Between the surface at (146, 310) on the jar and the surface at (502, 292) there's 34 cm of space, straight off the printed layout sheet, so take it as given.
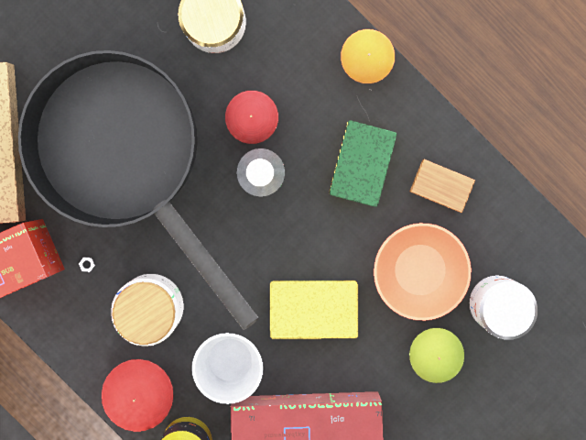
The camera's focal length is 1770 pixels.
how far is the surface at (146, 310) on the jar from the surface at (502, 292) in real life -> 34 cm
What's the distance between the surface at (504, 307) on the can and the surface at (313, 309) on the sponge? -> approx. 20 cm
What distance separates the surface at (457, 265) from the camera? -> approx. 178 cm
